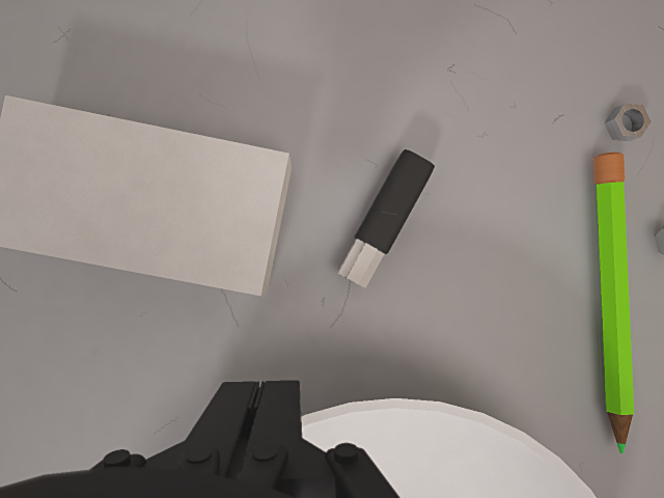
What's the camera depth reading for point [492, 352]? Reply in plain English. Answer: Close to 187 millimetres.
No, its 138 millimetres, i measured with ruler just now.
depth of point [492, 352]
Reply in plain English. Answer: It's 138 millimetres.
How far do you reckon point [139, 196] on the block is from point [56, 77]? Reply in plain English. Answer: It comes to 51 millimetres.
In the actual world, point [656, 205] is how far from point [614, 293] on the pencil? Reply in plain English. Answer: 32 millimetres
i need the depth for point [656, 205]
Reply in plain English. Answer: The depth is 141 millimetres.
